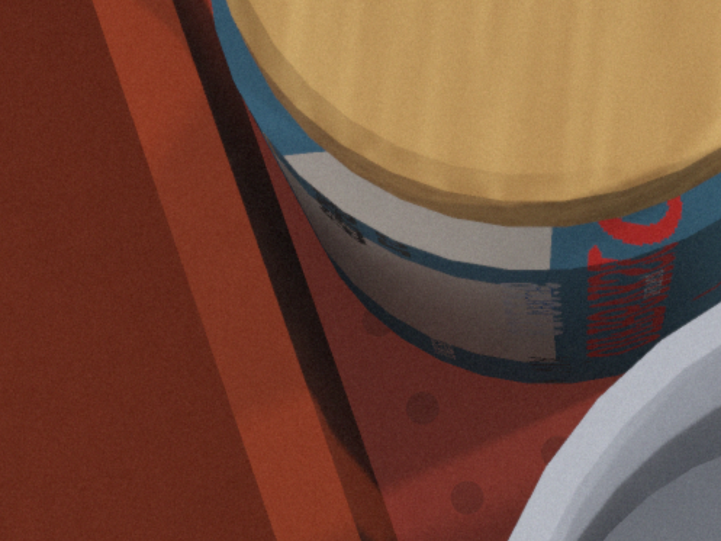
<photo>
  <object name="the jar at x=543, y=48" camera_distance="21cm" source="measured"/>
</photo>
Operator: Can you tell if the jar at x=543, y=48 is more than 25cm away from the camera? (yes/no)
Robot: No.
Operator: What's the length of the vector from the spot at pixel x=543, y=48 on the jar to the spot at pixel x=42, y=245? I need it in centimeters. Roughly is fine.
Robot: 12cm.
